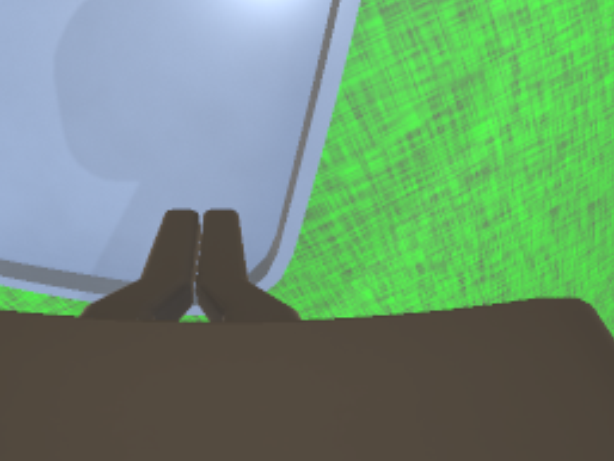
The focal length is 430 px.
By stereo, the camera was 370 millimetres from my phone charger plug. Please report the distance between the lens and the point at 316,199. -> ~169 millimetres
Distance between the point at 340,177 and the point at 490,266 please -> ~100 millimetres
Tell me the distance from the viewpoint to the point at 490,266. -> ~209 millimetres
